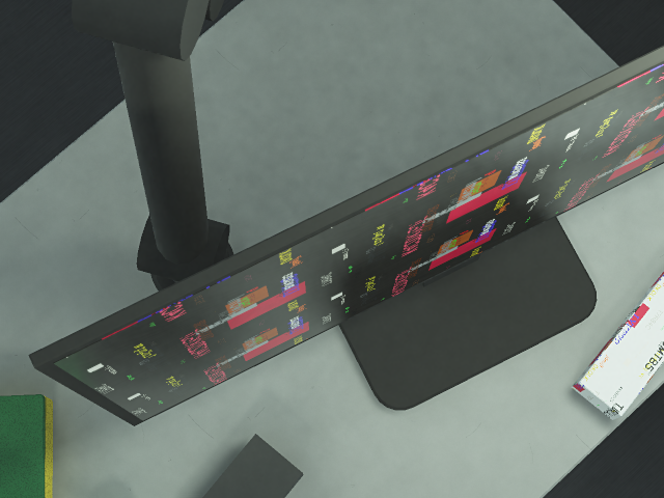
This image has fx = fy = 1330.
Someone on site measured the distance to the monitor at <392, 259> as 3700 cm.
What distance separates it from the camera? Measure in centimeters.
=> It looks closer to 91.7 cm, so I'd double-check that 3700 cm.
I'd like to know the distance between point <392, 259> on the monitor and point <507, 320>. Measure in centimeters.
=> 29.3 cm
